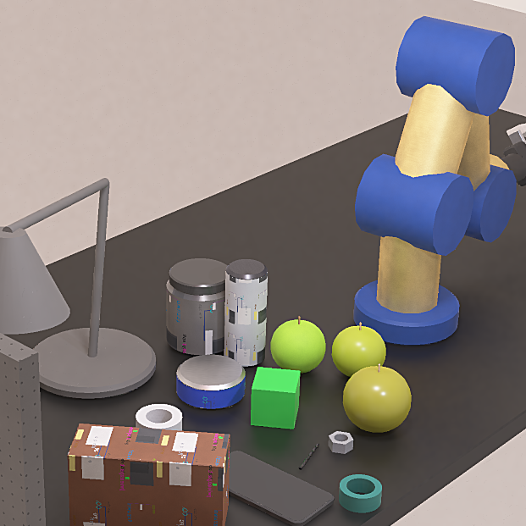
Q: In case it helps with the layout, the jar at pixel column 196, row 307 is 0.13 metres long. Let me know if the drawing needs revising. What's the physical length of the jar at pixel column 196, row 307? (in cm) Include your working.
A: True span: about 13.0 cm (as stated)
No estimate is needed, so the answer is 13.0 cm.
